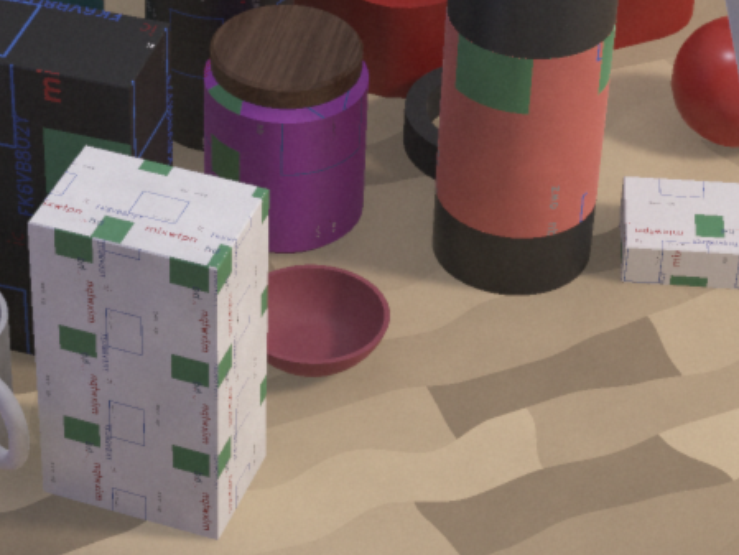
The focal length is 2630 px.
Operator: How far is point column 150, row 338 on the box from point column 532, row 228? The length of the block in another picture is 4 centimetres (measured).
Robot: 27.5 centimetres
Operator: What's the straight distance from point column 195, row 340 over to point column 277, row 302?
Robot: 20.2 centimetres
